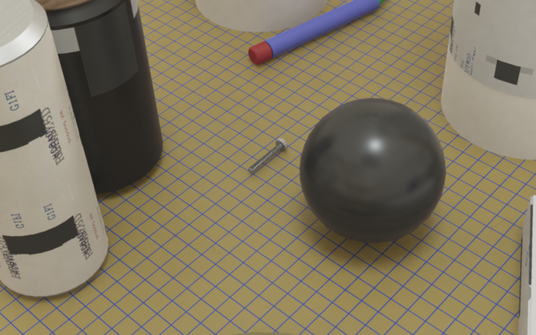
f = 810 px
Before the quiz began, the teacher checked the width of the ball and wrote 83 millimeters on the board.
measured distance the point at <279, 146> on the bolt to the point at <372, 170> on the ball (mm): 127
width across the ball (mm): 83
